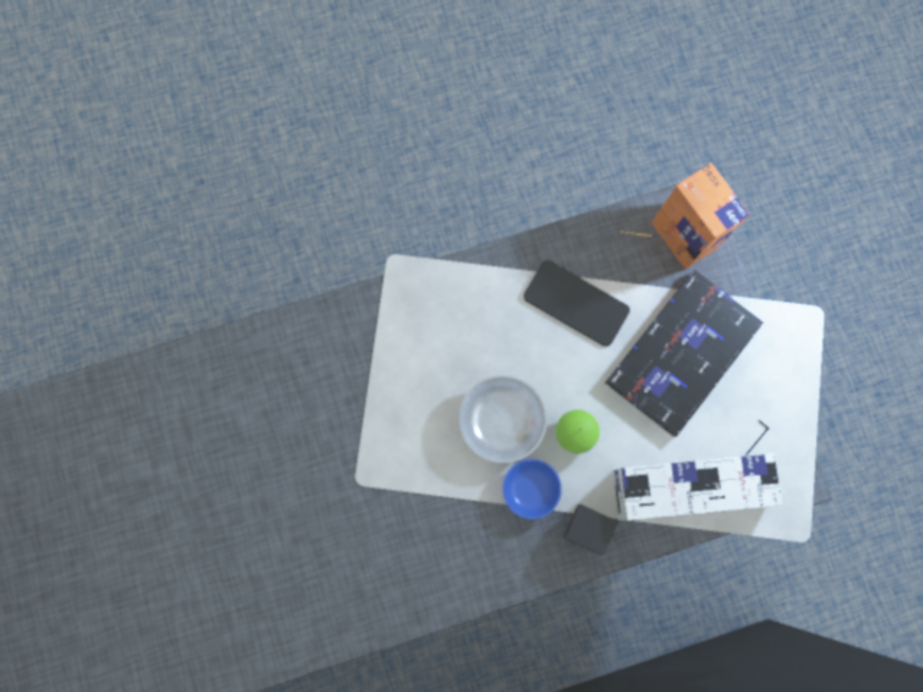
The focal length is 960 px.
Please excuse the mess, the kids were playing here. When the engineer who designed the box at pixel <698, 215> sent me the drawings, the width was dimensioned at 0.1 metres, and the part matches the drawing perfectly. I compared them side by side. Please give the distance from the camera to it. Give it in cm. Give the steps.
Physical size ≈ 10.0 cm (your figure)
Edges: (675, 186), (720, 244)
Size in pixels = √((720 − 675)² + (244 − 186)²) = 73 px
Distance from the camera = focal length × physical size / size in pixels = 960 × 10.0 / 73 = 131.5 cm
